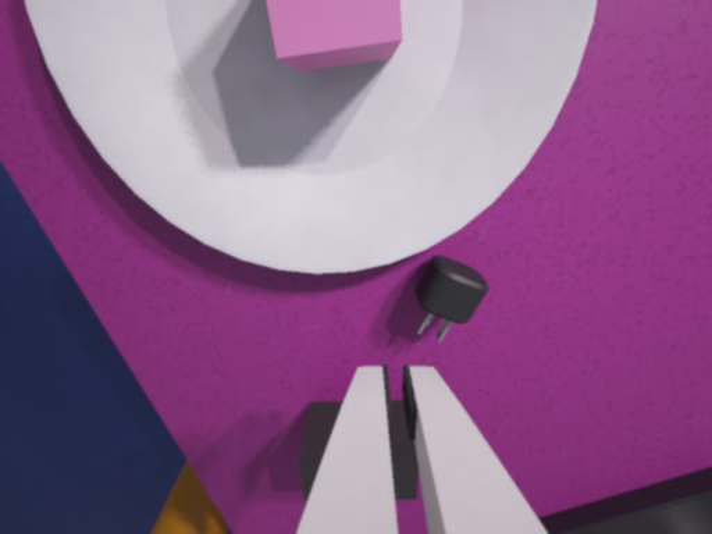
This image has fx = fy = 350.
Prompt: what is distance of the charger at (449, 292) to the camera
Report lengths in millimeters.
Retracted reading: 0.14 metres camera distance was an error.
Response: 177 mm

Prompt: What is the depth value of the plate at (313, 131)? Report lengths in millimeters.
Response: 170 mm

